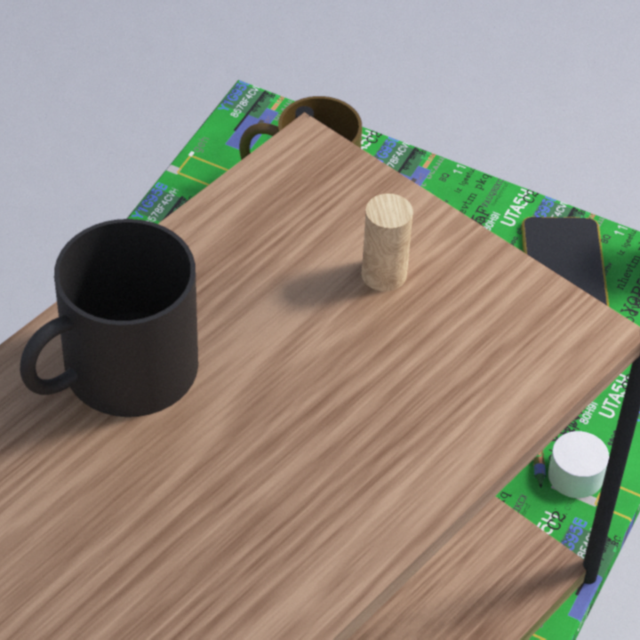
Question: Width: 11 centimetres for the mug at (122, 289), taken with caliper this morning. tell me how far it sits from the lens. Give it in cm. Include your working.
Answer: Physical size ≈ 11.0 cm, as given
Edges: (56, 296), (197, 338)
Apparent size = √((197 − 56)² + (338 − 296)²) = 147 px
Focal length ≈ 1930 px
Depth = focal length × physical size ÷ apparent size = 1930 × 11.0 ÷ 147 = 144.4 cm
